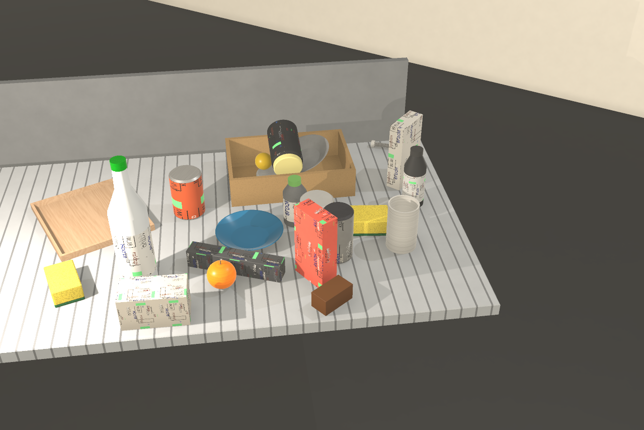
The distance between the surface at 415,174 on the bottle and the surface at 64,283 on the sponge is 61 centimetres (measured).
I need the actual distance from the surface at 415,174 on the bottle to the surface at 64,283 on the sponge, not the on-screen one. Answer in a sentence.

I get 61 centimetres.

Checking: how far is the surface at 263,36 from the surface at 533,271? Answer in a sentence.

It comes to 186 centimetres.

